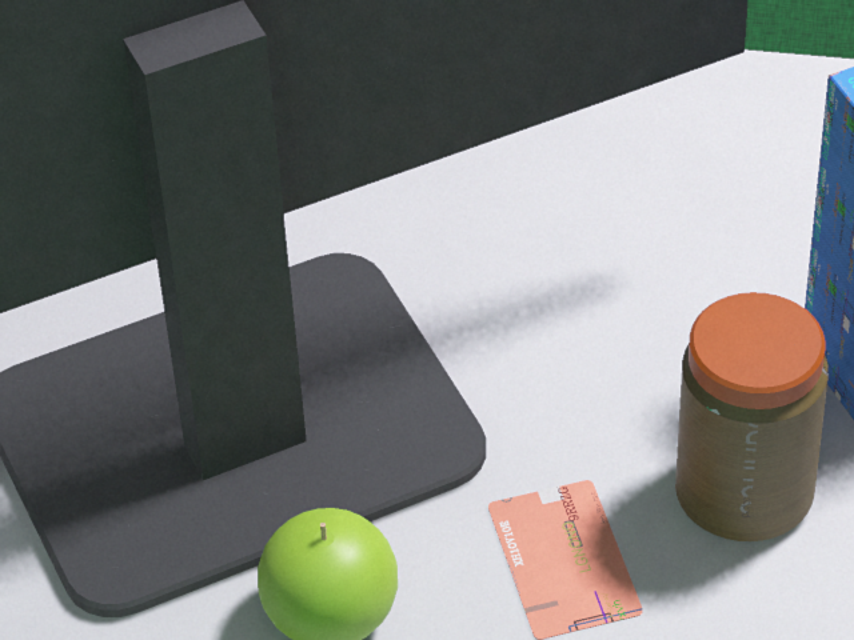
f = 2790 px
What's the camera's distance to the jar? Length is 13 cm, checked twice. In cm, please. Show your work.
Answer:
Real span = 13.0 cm (your figure)
Edges: (743, 541), (760, 292)
Span in pixels = √((760 − 743)² + (541 − 292)²) = 250 px
Distance from the camera = focal length × real span / span in pixels = 2790 × 13.0 / 250 = 145.1 cm
